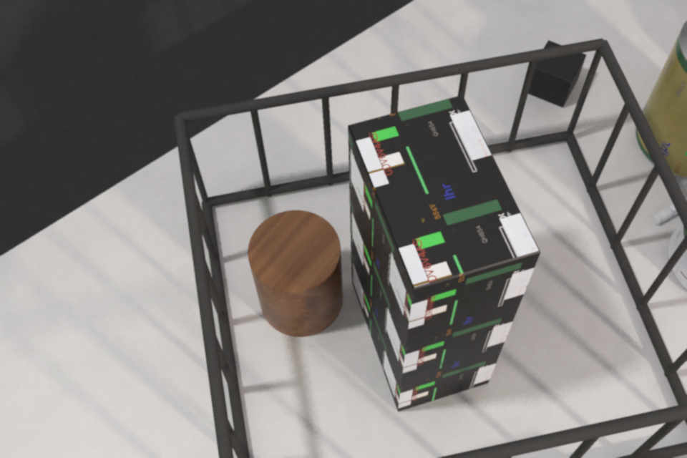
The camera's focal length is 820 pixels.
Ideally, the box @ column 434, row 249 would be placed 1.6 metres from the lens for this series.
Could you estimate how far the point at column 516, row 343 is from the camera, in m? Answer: 0.552 metres.
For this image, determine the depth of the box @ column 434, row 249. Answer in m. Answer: 0.381 metres.
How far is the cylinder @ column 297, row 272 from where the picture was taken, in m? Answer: 0.502 metres.
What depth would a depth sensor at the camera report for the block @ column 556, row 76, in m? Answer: 0.626 metres.
